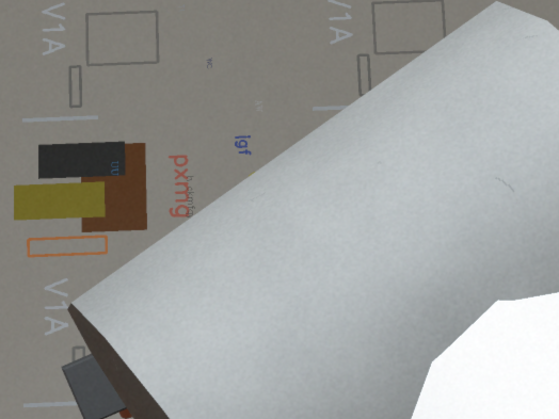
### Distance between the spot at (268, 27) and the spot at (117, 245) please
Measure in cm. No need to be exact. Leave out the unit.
22

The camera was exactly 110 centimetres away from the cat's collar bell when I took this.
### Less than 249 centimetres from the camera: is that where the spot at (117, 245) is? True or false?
True.

